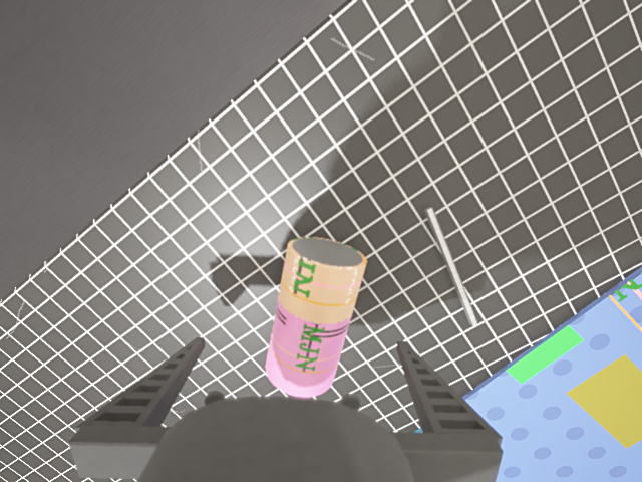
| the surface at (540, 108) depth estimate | 119mm. |
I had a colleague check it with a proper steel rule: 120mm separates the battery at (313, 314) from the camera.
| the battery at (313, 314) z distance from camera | 120mm. |
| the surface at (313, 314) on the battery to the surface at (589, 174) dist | 137mm. |
